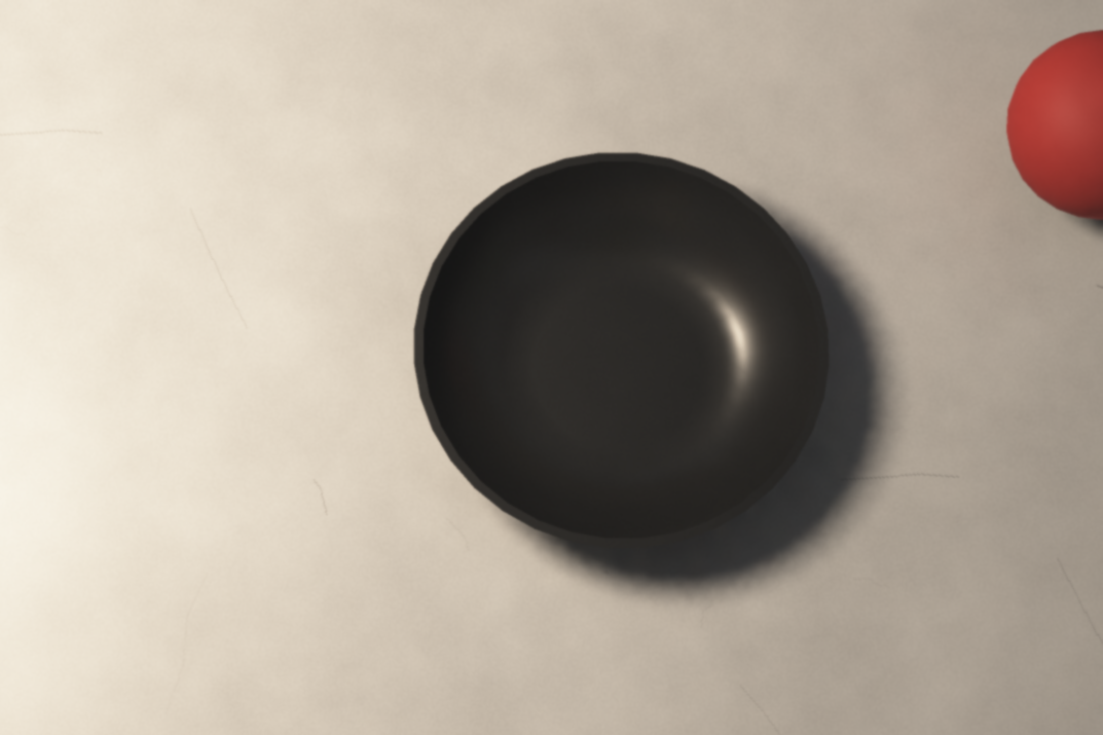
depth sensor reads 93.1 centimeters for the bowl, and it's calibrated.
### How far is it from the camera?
93.1 centimeters

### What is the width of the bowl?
12.9 centimeters

